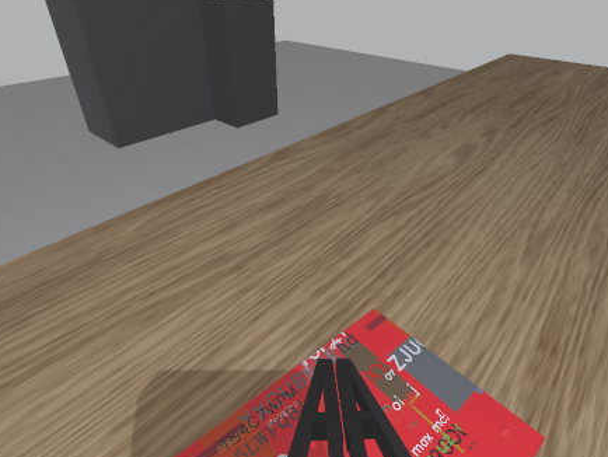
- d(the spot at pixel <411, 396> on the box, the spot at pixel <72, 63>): 109 inches
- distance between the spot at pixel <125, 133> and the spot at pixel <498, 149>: 92 inches
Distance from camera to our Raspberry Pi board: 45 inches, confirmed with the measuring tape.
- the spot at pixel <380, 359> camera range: 10 inches
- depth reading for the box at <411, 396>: 10 inches
